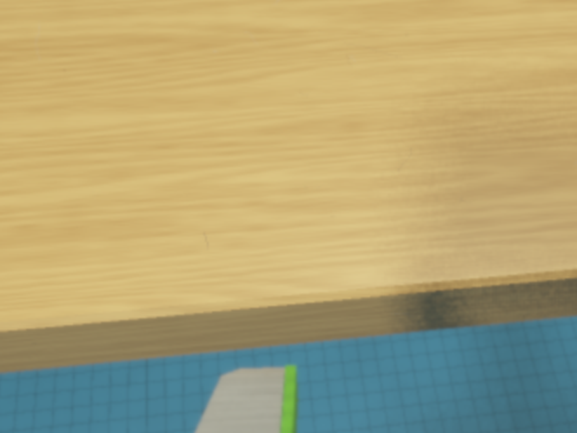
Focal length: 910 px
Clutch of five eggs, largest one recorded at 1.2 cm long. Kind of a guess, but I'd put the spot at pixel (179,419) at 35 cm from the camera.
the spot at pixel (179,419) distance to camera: 95 cm
